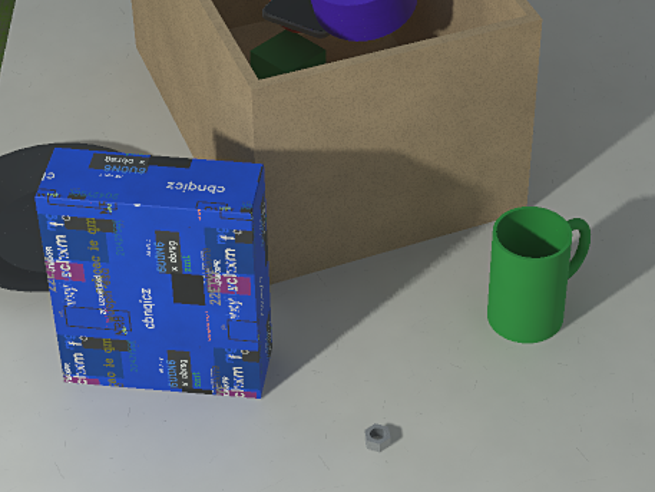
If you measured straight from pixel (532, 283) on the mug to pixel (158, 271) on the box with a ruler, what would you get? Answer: 0.31 m
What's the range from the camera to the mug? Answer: 1.44 m
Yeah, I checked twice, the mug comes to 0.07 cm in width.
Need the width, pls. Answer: I think there's been a mix-up: it looks like 0.07 m, not 0.07 cm.
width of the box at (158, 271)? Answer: 0.17 m
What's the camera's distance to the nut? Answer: 1.38 m
